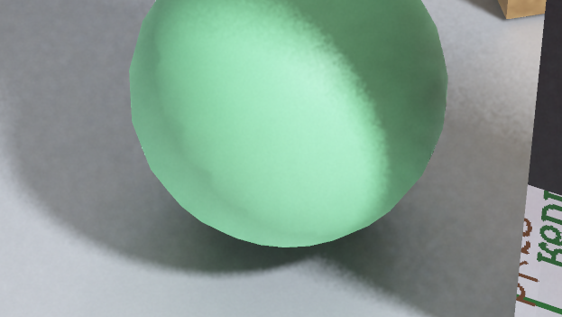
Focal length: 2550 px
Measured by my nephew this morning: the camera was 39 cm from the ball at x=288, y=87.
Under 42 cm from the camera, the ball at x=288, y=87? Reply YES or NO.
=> YES.
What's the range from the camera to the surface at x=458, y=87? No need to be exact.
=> 46 cm.
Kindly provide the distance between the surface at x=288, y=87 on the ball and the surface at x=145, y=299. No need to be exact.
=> 5 cm.
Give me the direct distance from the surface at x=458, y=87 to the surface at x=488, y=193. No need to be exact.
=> 3 cm.
